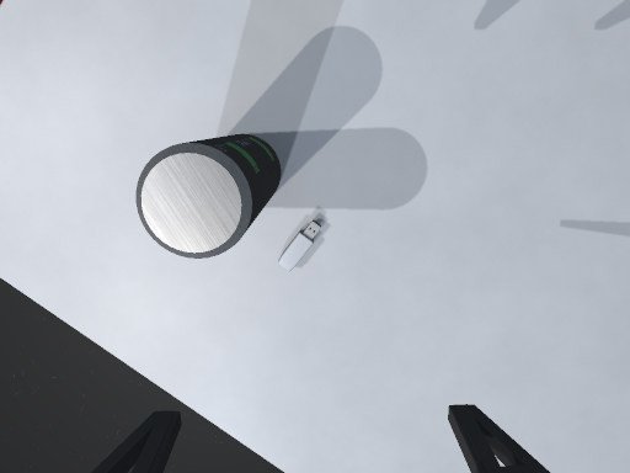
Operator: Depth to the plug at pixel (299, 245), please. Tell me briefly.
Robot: 33.4 cm or so.
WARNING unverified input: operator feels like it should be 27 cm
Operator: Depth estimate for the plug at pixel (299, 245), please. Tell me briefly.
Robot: Somewhere near 33.4 cm.
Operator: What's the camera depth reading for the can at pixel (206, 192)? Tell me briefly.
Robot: About 20.2 cm from the camera.
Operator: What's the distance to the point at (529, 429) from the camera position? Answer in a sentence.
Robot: The camera is 37.9 cm from the point at (529, 429).
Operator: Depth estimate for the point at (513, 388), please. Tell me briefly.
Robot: Maybe 37 cm.
